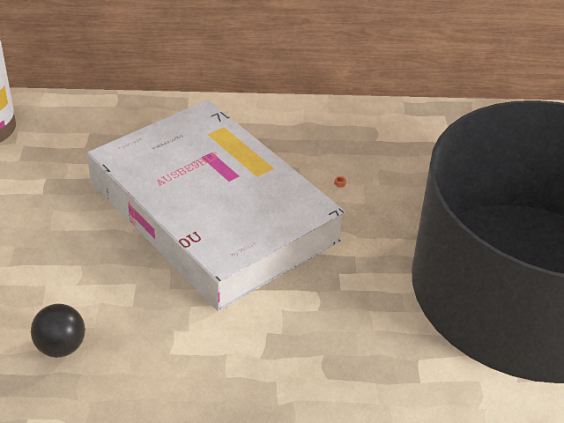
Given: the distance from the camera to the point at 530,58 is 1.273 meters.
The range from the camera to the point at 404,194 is 0.839 meters.
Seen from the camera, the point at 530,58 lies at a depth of 1.273 meters.
